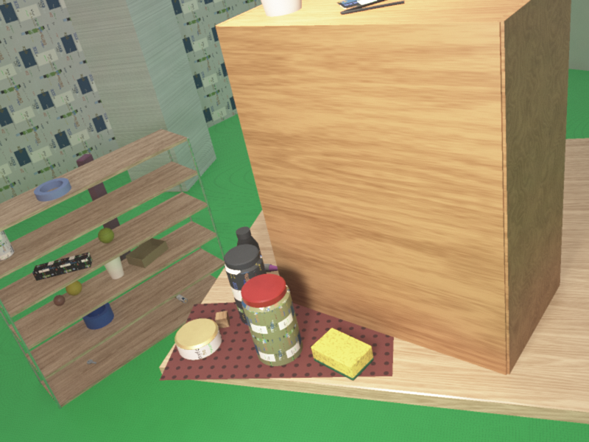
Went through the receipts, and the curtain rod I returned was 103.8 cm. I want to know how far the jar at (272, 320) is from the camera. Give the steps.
Actual span ≈ 16.4 cm
Edge pixels: (260, 275), (282, 365)
Span in the image = sqrt((282 - 260)^2 + (365 - 275)^2) = 93 px
Focal length ≈ 600 px
Depth = focal length * actual span / span in the image = 600 * 16.4 / 93 = 105.8 cm
